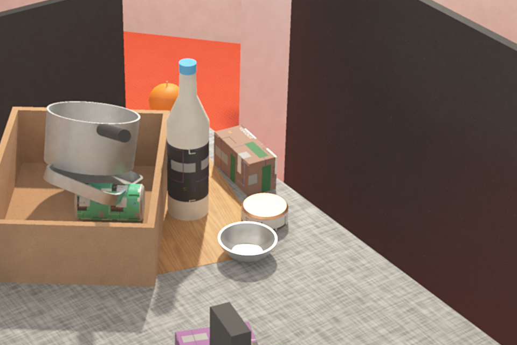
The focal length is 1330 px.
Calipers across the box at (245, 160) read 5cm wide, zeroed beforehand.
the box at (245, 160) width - 5cm
